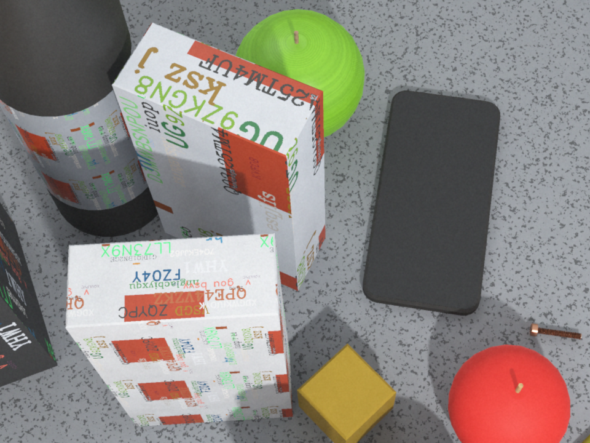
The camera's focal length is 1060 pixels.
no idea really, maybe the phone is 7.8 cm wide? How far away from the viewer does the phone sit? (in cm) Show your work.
Real size ≈ 7.1 cm
Opposite edges: (376, 193), (489, 210)
Size in pixels = √((489 - 376)² + (210 - 193)²) = 114 px
Distance = focal length · real size / size in pixels = 1060 · 7.1 / 114 = 66.0 cm
